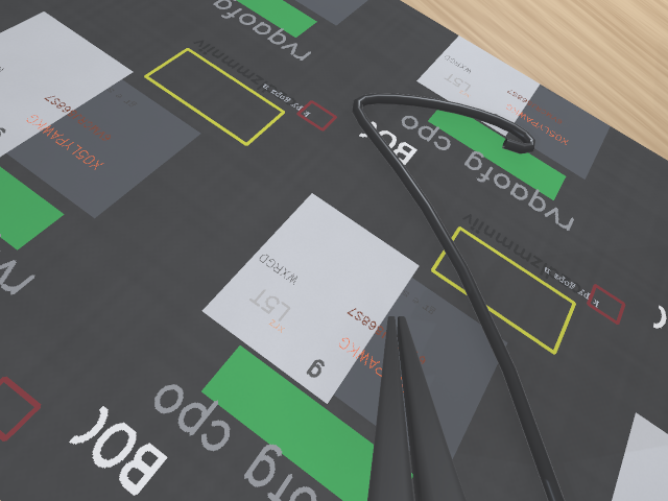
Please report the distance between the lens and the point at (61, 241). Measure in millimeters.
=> 150 mm
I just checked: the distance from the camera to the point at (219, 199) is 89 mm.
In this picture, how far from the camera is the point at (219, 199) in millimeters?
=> 89 mm
